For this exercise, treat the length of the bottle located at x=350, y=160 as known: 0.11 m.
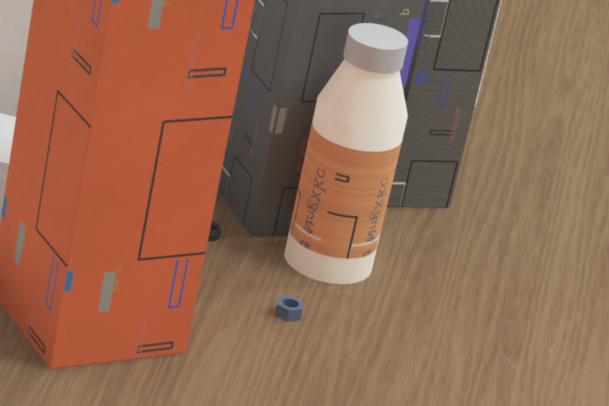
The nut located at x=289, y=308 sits 1.04 m from the camera.
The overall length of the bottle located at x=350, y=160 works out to 0.11 m.
